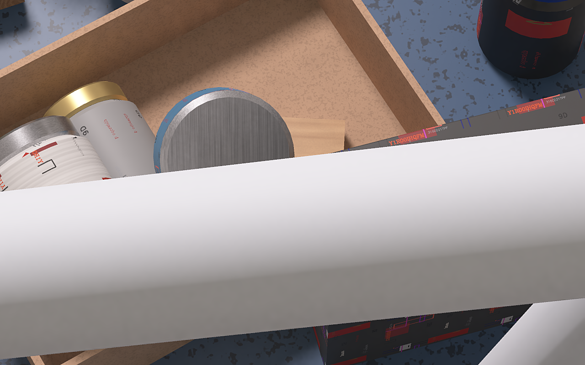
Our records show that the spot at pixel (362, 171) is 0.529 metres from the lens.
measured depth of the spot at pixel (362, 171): 0.529 metres
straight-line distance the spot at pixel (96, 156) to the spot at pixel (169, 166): 0.035 metres
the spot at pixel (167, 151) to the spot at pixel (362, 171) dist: 0.375 metres
